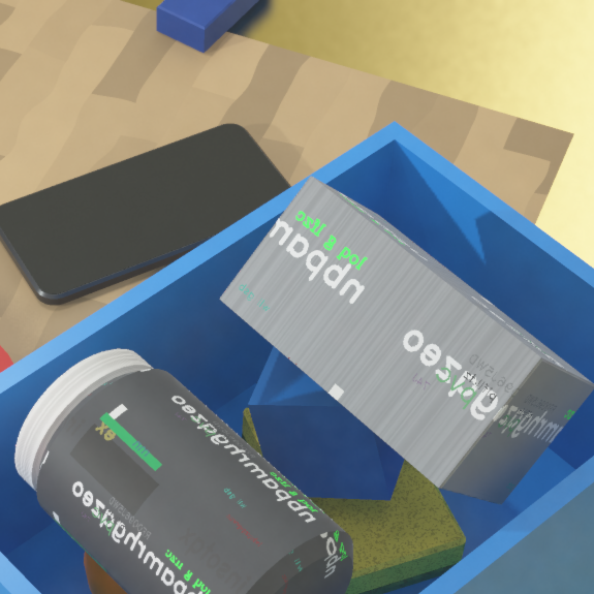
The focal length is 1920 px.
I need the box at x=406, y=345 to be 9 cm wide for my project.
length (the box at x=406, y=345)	14.7 cm
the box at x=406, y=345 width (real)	7 cm
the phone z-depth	102.2 cm
